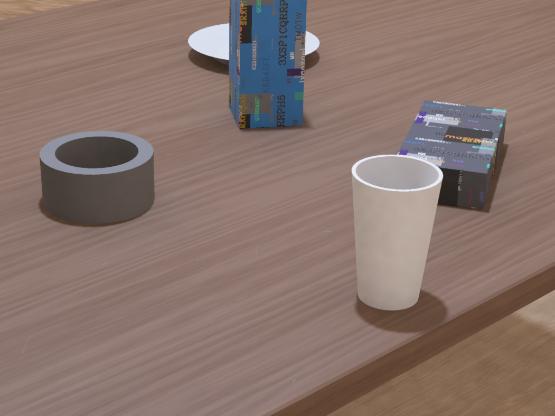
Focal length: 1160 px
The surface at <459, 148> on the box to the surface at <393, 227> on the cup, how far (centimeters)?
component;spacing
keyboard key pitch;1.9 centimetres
26.8
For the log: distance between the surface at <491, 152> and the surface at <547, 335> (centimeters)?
154.7
